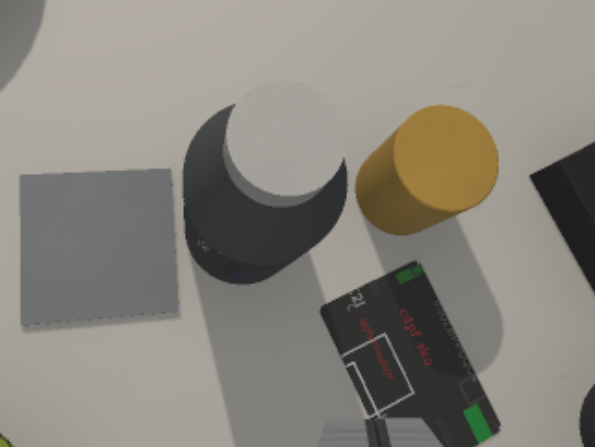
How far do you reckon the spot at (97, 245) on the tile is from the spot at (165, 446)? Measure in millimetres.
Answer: approximately 88 millimeters
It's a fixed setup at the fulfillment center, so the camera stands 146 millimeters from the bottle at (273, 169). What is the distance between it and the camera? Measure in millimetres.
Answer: 146 millimeters
